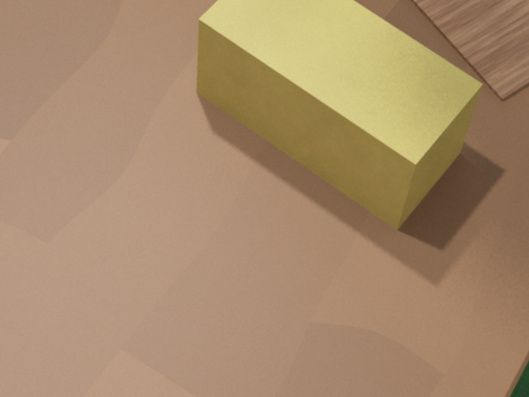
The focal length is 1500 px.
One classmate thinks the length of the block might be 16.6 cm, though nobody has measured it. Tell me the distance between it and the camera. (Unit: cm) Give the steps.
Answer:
Physical span: about 13.7 cm
Edge pixels: (215, 3), (450, 164)
Span in the image = sqrt((450 - 215)^2 + (164 - 3)^2) = 285 px
Distance from the camera = focal length * physical span / span in the image = 1500 * 13.7 / 285 = 72.1 cm
